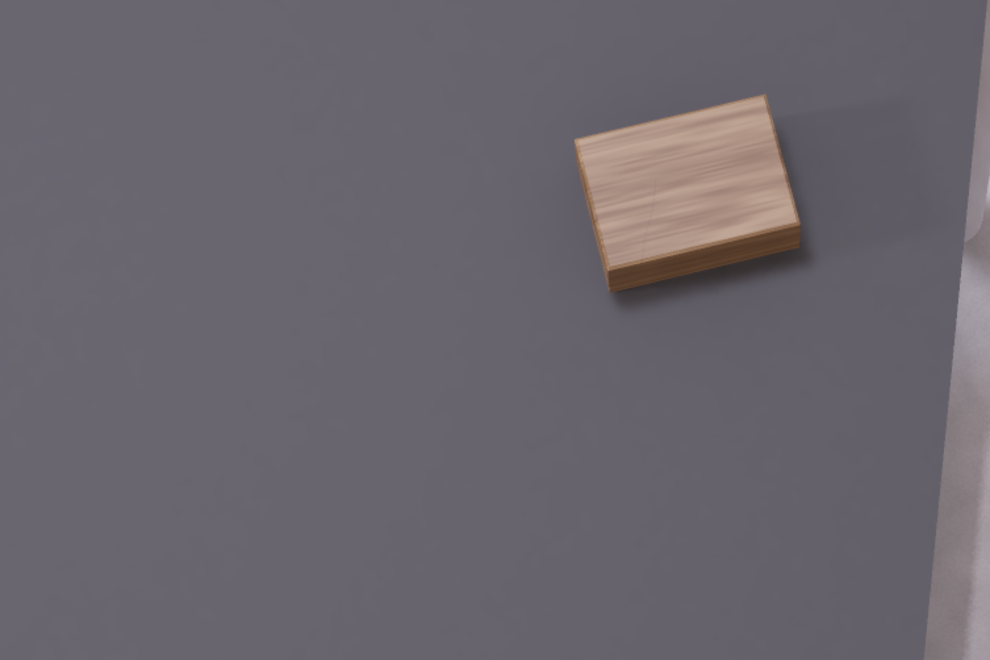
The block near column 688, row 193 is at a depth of 138 cm.
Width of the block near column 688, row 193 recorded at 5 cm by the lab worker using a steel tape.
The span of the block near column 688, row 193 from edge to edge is 5 cm.
